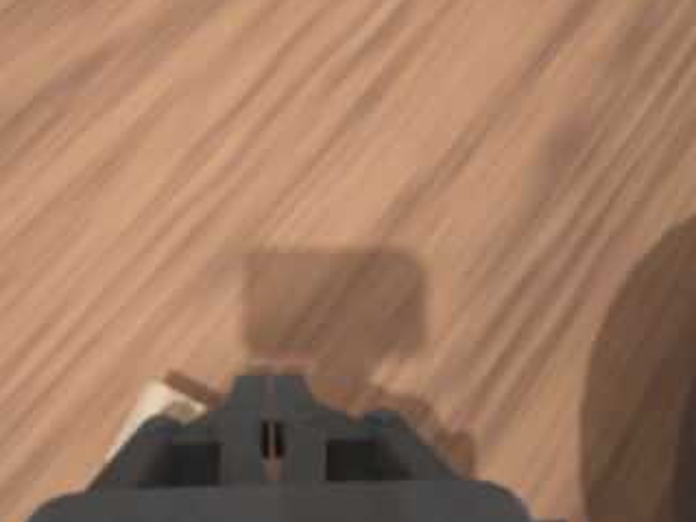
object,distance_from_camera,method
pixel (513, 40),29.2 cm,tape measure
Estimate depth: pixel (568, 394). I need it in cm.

25 cm

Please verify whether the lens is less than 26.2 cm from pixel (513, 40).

no

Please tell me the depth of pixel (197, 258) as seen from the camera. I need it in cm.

24.5 cm

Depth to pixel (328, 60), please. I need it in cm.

27.8 cm

